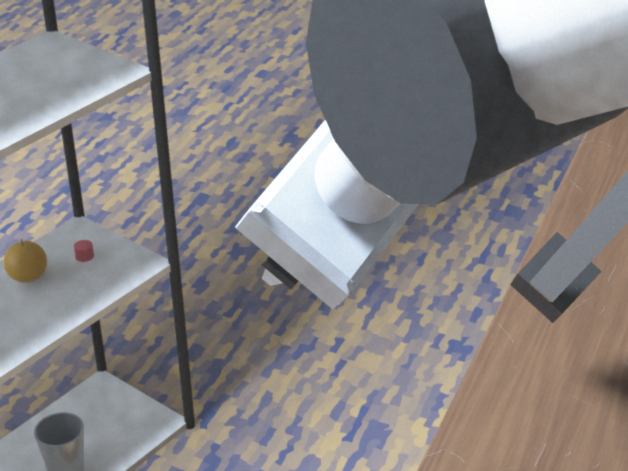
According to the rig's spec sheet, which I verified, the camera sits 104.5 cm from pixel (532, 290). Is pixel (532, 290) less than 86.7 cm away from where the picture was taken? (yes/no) No
